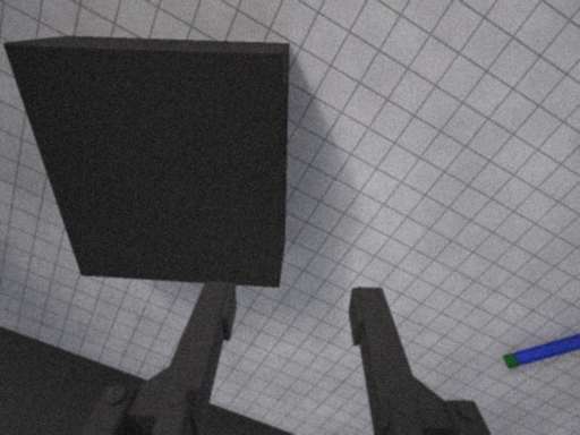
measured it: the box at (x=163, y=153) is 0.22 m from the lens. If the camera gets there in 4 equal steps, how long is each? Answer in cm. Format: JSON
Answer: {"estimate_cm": 5.5}
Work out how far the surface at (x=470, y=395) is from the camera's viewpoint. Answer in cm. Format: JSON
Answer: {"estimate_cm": 40.9}
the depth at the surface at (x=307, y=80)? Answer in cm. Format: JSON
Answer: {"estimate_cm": 25.2}
